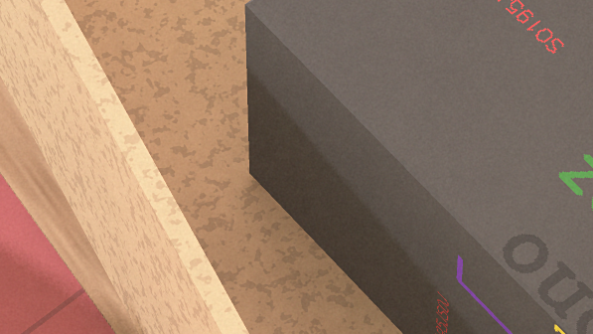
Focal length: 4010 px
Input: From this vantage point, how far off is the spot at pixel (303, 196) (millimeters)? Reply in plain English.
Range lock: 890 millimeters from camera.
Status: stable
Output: No need to estimate: it's 890 millimeters.
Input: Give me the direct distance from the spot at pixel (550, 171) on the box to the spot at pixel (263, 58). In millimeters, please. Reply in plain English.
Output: 72 millimeters
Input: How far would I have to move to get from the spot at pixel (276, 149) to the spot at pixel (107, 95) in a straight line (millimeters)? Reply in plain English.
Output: Straight line: 61 millimeters.
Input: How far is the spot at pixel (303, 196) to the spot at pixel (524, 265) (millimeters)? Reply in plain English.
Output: I get 87 millimeters.
